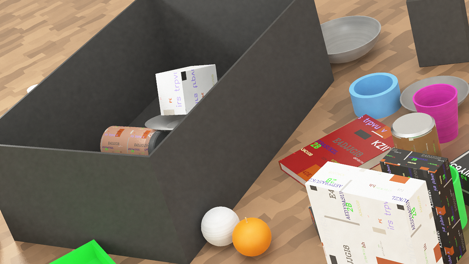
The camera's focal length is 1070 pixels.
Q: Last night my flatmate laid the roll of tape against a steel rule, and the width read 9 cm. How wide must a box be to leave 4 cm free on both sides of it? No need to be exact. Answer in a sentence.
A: Going by the figure you gave, it's 17 cm.
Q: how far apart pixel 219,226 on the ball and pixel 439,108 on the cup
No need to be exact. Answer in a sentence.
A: Between pixel 219,226 on the ball and pixel 439,108 on the cup, the distance is 43 cm.
